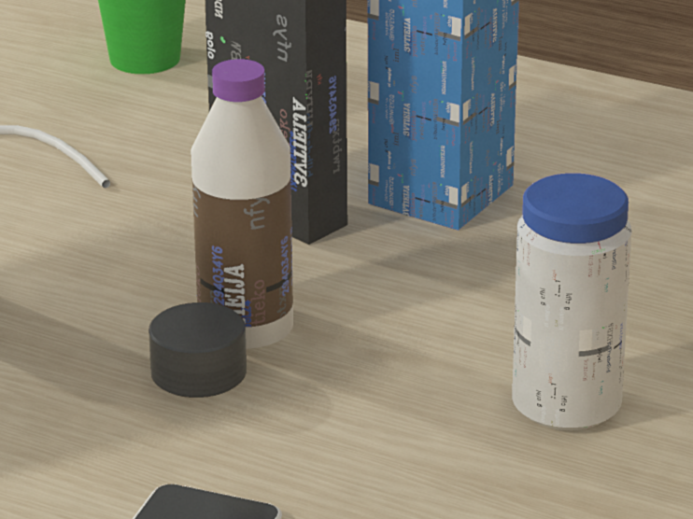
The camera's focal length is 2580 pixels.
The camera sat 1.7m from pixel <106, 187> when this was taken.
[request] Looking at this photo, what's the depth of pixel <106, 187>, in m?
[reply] 1.7m
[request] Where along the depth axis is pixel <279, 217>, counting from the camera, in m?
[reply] 1.49m
